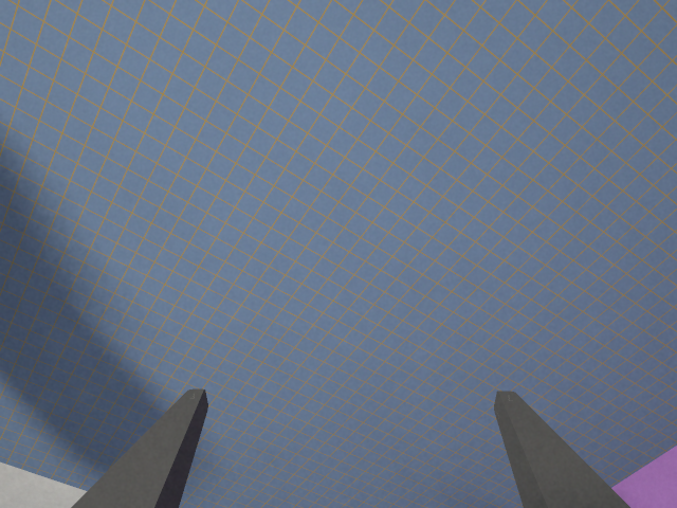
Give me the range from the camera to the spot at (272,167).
9.4 inches

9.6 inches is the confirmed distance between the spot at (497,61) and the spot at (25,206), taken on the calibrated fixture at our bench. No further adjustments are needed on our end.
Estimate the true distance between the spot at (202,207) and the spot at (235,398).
5.5 inches

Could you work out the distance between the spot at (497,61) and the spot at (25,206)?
9.6 inches

